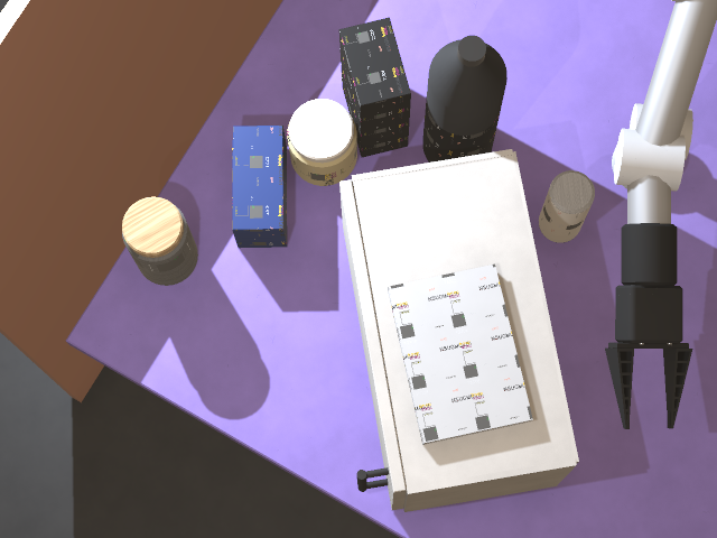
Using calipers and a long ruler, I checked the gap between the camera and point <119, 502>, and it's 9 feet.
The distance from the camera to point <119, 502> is 9 feet.
